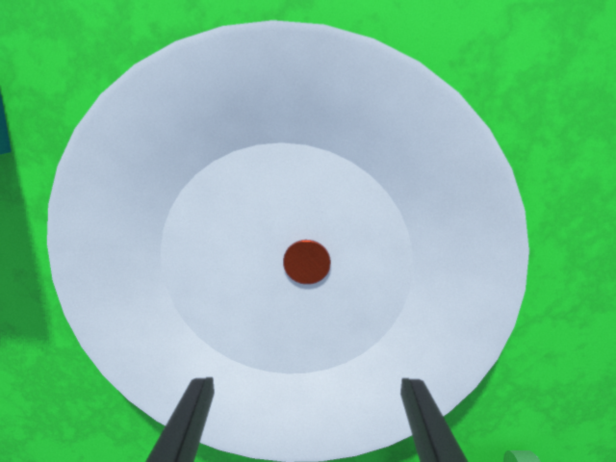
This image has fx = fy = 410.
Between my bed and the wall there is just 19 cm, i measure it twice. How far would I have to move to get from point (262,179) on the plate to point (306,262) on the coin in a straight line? About 4 cm.
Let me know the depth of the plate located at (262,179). About 19 cm.
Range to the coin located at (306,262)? About 20 cm.
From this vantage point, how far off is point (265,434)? About 22 cm.
